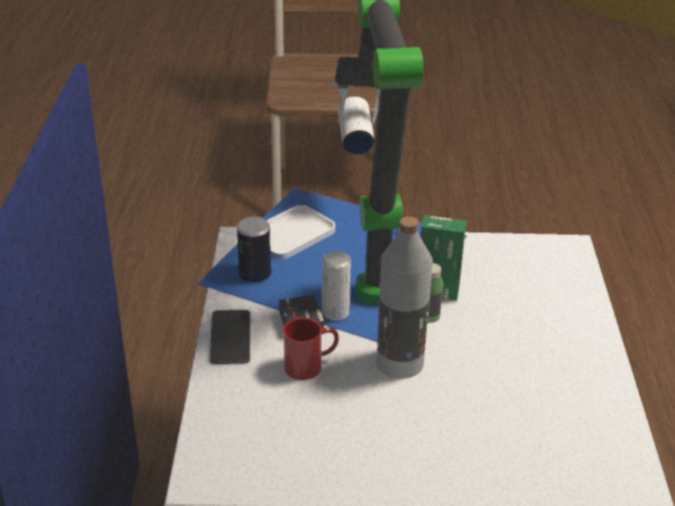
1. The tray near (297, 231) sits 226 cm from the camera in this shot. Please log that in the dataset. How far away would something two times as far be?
452 cm.
